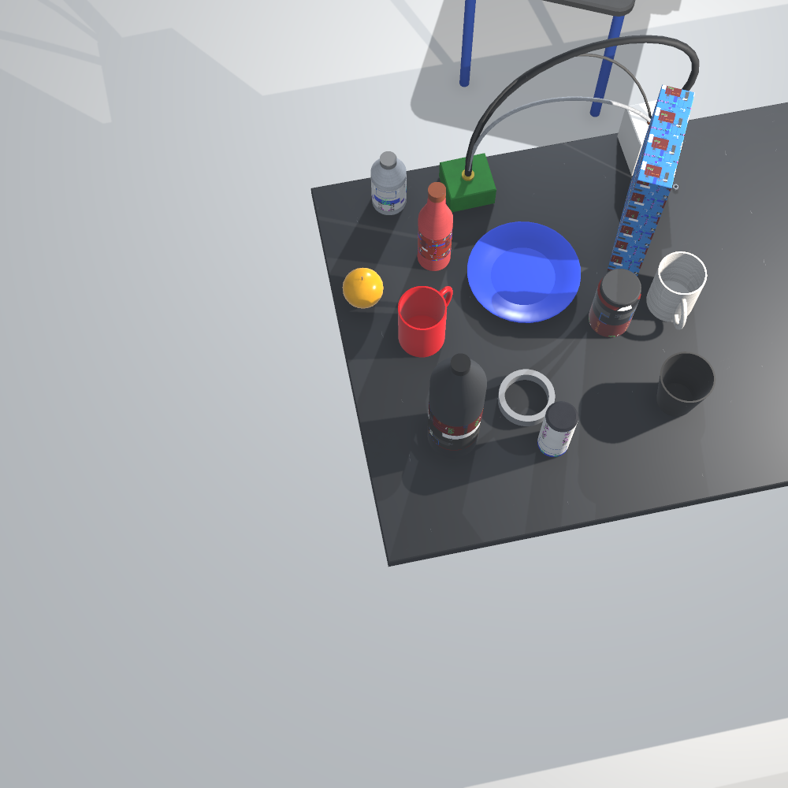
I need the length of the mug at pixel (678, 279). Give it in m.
approximately 0.13 meters
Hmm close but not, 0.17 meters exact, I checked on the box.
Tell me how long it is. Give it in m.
0.17 meters
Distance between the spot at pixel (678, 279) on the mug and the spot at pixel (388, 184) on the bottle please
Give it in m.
approximately 0.73 meters
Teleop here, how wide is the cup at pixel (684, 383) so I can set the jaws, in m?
approximately 0.15 meters
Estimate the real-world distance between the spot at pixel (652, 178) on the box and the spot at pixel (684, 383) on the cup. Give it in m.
approximately 0.52 meters
